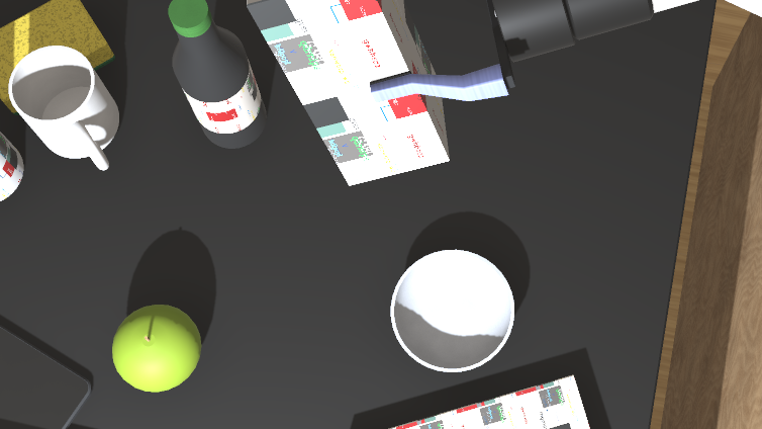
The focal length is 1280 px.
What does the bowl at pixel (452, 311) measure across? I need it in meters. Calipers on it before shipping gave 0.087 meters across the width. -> 0.087
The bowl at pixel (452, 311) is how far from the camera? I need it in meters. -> 0.927
